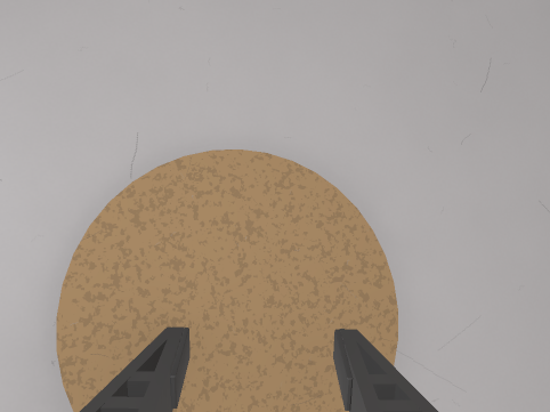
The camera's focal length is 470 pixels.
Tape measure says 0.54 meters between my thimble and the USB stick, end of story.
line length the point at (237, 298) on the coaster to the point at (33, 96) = 0.082 meters.
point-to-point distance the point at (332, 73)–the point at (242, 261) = 0.07 meters.
